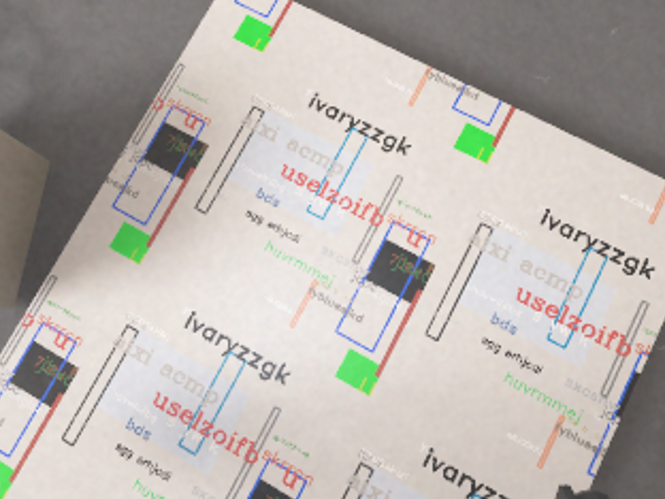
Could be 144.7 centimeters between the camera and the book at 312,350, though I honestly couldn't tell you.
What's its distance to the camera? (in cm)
13.5 centimeters
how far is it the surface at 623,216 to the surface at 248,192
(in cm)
9.1 centimeters
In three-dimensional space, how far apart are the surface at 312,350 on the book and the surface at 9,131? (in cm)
10.2 centimeters
